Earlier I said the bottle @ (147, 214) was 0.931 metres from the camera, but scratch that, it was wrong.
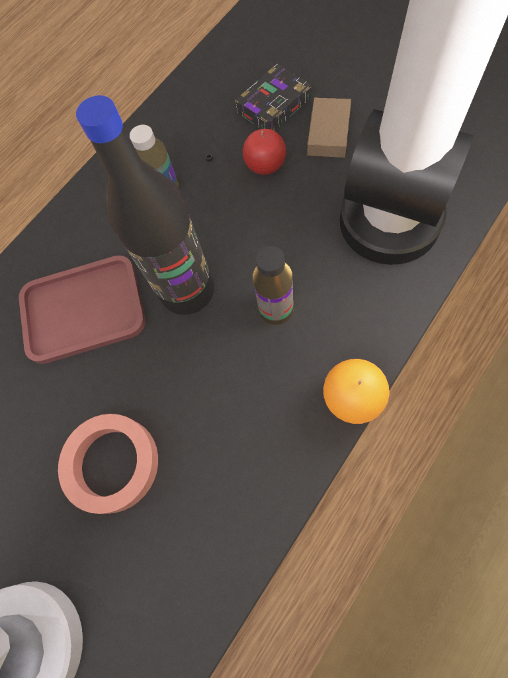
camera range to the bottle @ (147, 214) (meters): 0.427
